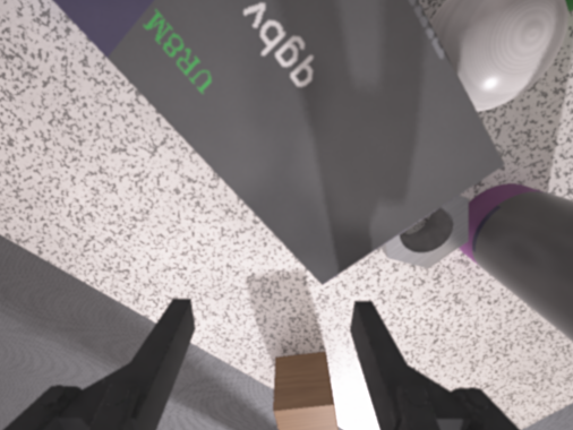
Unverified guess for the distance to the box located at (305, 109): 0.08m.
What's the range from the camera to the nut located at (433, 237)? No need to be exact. 0.13m
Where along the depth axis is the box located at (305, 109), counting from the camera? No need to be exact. 0.07m
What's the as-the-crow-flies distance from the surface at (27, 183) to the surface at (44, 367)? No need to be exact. 1.42m
